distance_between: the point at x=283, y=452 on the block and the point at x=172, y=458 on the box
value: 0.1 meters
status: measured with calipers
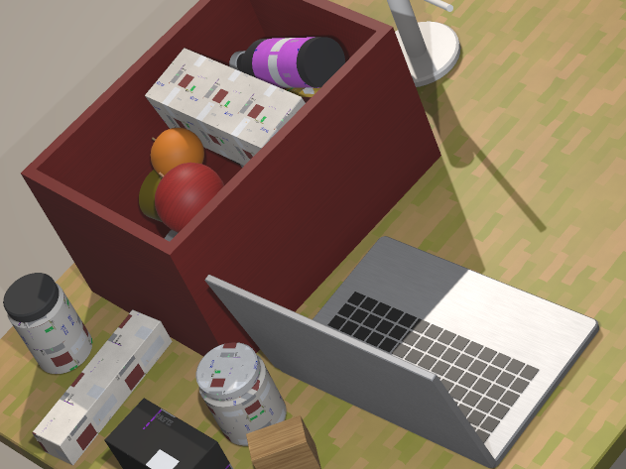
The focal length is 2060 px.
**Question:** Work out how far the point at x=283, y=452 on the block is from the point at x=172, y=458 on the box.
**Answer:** 0.1 meters

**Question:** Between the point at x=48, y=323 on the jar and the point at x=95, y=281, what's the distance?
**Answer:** 0.1 meters

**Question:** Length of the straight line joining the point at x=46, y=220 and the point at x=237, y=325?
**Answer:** 1.26 meters

